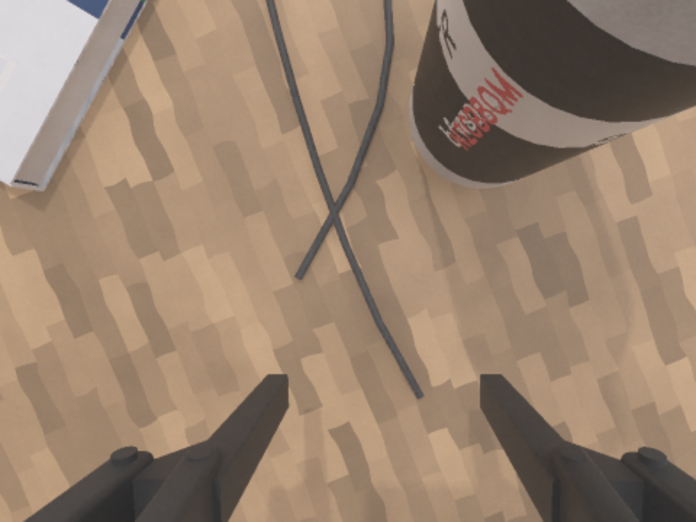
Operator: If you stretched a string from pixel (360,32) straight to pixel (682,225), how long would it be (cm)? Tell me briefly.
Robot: Straight-line distance, pixel (360,32) to pixel (682,225): 16.1 cm.
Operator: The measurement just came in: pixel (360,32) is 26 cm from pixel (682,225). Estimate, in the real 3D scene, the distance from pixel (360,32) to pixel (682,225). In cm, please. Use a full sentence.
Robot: The segment joining pixel (360,32) and pixel (682,225) has a length of 26 cm.
